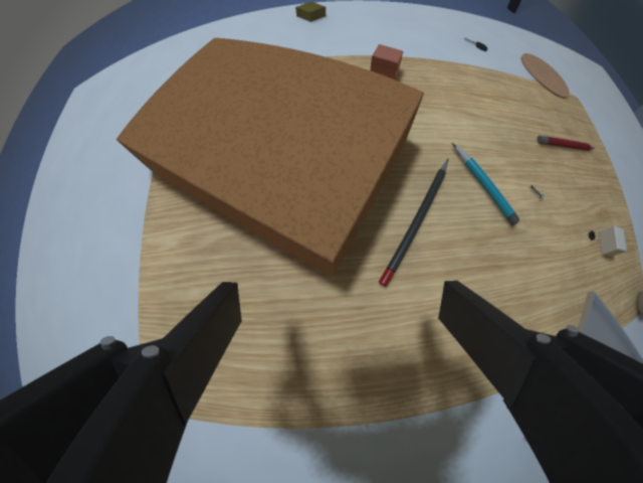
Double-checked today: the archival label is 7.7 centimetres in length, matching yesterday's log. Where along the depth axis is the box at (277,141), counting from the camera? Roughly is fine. ~15 centimetres
